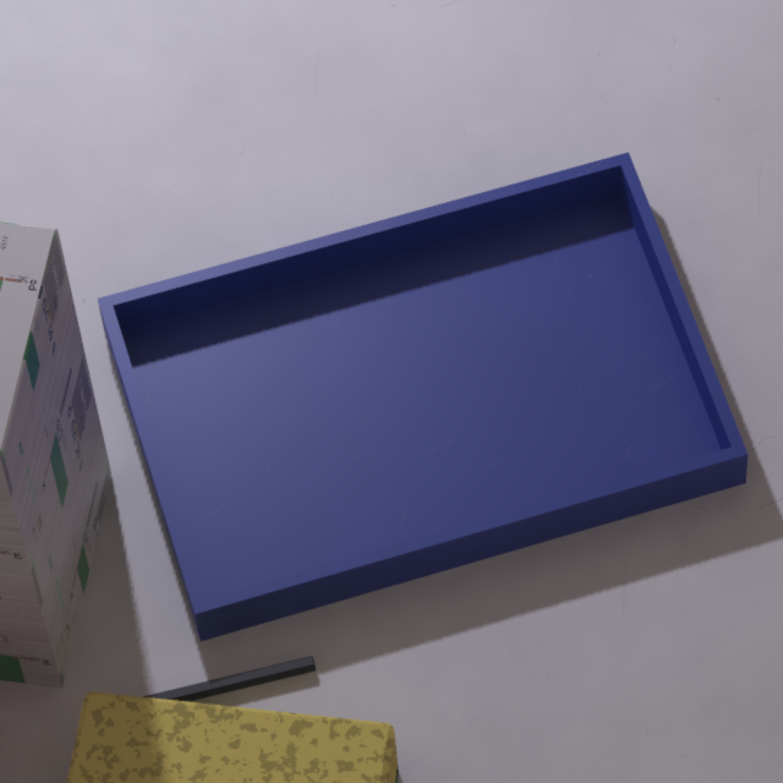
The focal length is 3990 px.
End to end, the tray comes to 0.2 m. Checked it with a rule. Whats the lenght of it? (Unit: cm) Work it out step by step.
True size ≈ 20.0 cm (given)
There's nothing to calculate: the length is 20.0 cm.
